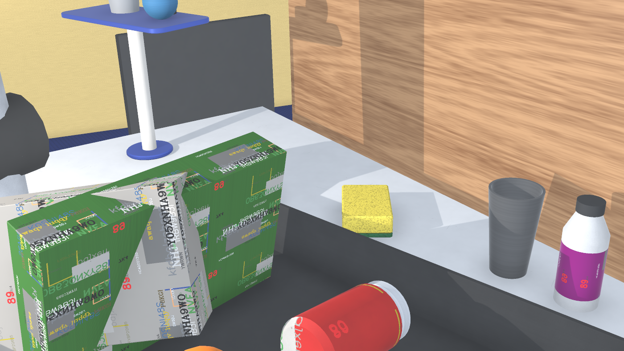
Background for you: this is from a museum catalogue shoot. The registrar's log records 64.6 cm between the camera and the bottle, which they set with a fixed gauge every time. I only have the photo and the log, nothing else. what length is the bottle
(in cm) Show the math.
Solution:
Distance from the camera ≈ 64.6 cm, as given
Opposite edges: (573, 311), (592, 195)
Span in the image = sqrt((592 - 573)^2 + (311 - 195)^2) = 118 px
Focal length ≈ 670 px
True span = distance from the camera * span in the image / focal length = 64.6 * 118 / 670 = 11.4 cm
